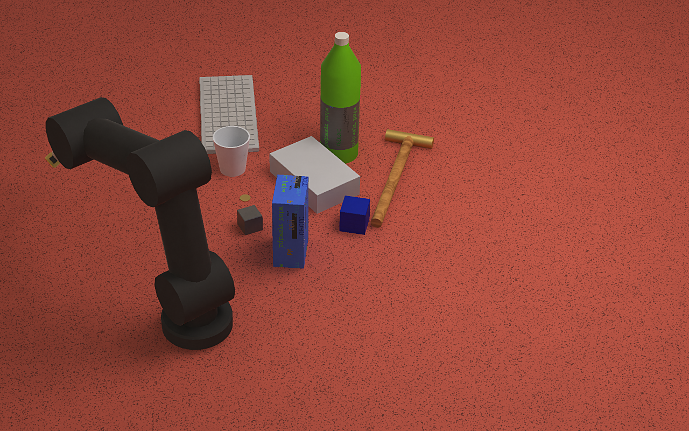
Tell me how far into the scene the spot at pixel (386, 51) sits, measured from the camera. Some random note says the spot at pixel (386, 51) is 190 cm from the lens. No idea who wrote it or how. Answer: 321 cm
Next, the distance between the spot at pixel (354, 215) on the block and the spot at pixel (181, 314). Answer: 48 cm
